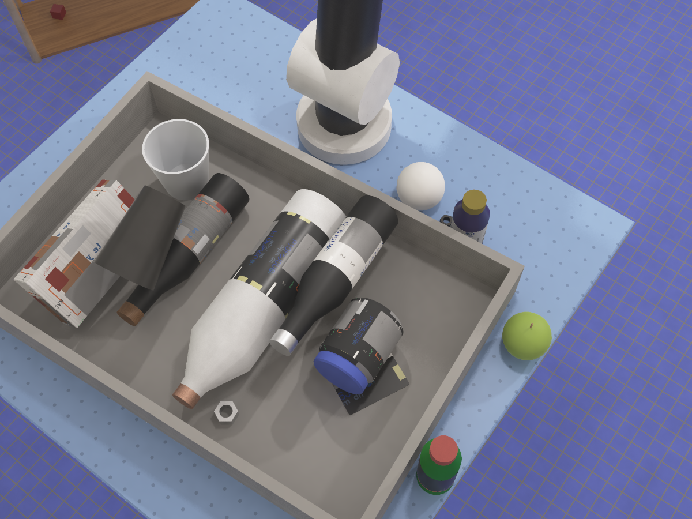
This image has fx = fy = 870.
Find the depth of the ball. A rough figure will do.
117 cm
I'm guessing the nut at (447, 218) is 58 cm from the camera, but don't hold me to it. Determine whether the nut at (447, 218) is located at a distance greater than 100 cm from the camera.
yes
